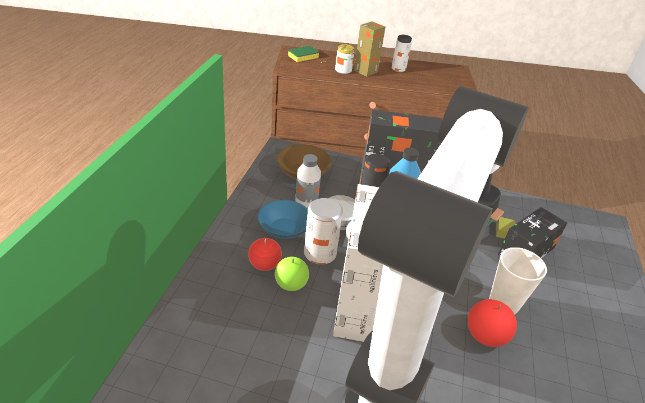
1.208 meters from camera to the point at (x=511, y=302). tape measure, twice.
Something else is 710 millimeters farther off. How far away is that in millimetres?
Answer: 1918 millimeters.
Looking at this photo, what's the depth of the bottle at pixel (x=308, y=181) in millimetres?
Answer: 1430 millimeters.
